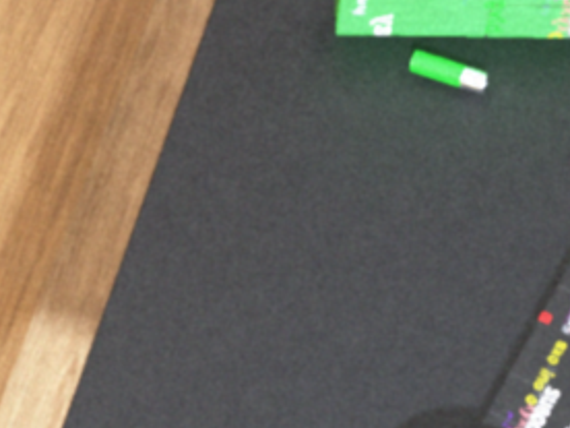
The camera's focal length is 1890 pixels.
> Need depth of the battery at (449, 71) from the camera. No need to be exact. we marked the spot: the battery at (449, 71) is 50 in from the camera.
50 in
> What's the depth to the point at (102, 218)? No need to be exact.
84 in
